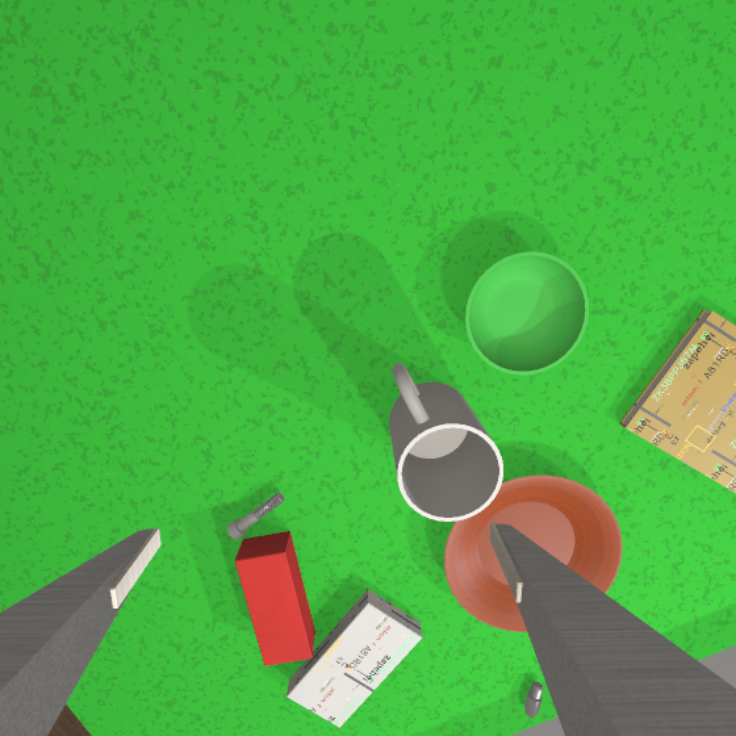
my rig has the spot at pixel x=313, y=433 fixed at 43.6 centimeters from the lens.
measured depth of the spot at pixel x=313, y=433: 43.6 centimeters
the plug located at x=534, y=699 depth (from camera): 49.4 centimeters
